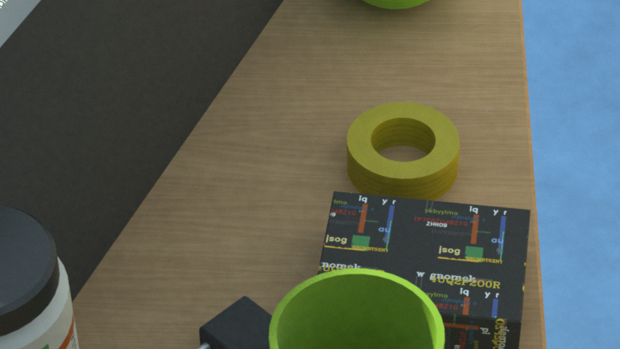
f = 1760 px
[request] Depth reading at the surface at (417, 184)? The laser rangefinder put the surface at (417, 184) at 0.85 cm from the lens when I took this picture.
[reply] 0.85 cm can't be right. It looks like about 0.848 m.
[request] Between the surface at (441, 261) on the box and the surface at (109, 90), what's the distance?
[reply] 0.168 m
